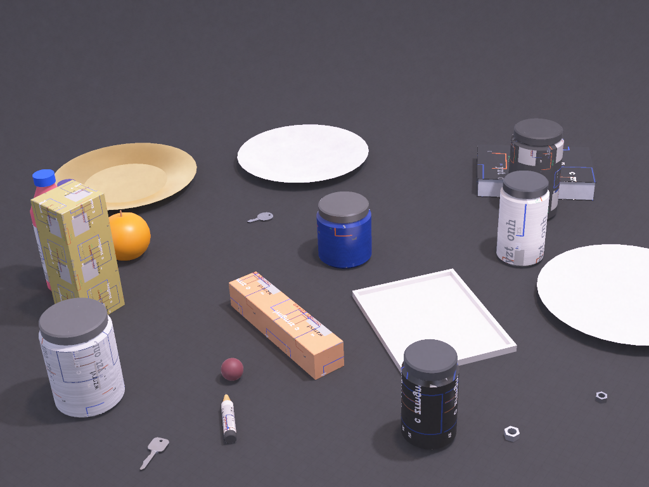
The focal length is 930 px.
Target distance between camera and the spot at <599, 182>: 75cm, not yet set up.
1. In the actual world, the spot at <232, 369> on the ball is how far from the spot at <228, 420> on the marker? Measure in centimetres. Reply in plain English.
8.6 cm
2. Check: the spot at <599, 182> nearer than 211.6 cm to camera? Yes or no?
Yes
